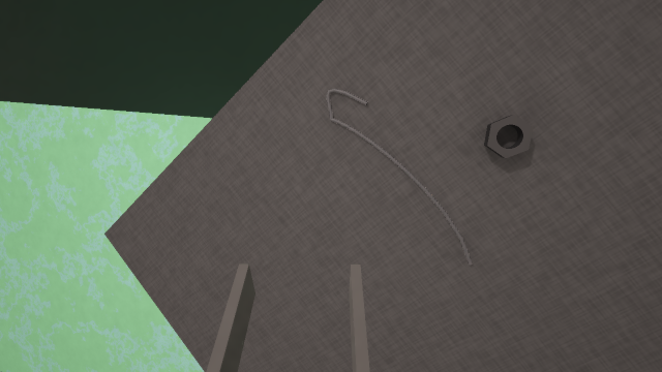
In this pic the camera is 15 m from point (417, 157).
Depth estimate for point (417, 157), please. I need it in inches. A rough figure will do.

Roughly 15 inches. The 15 m figure must have the wrong number or unit.

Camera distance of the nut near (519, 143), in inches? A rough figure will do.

13 inches

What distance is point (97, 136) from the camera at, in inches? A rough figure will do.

62 inches

